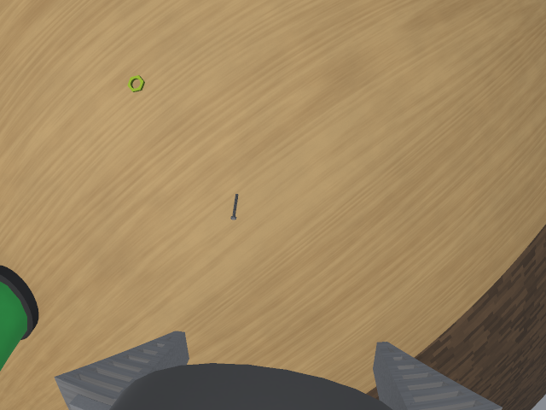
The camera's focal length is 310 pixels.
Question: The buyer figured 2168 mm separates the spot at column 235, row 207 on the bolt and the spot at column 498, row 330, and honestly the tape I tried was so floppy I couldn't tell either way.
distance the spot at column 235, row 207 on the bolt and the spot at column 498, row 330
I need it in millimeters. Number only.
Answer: 2117

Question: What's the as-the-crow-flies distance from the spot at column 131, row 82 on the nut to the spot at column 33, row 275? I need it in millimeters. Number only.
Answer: 226

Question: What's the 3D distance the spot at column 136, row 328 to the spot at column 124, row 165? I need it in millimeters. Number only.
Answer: 173

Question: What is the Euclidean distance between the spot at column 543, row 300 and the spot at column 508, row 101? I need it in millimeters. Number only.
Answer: 2273

